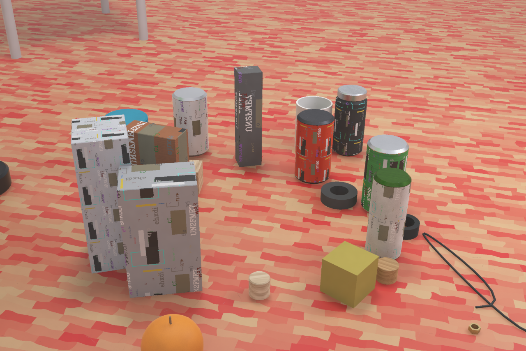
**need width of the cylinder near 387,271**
0.03 meters

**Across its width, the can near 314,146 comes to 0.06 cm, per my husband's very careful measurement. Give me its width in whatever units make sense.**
That 0.06 cm doesn't fit this picture. I'd estimate 0.06 meters.

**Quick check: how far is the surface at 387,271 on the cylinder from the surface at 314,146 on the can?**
0.3 meters

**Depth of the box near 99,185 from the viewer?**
0.79 meters

